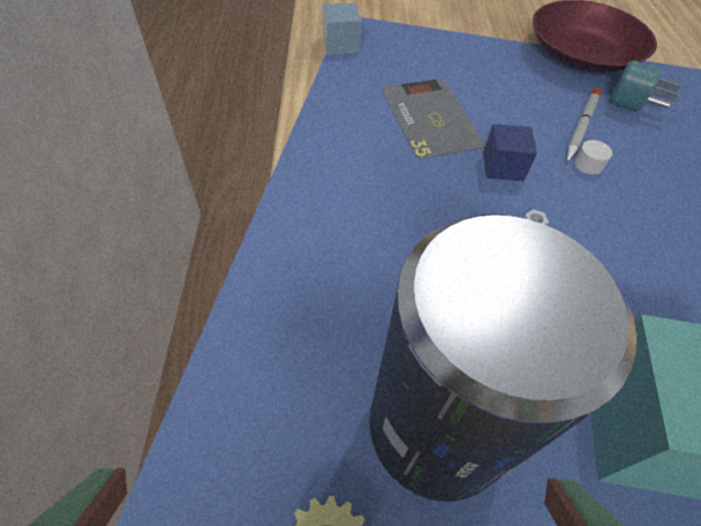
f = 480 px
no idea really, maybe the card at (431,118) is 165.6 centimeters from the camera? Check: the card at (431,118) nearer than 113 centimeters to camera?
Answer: yes
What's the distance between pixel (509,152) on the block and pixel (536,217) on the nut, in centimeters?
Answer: 4.6
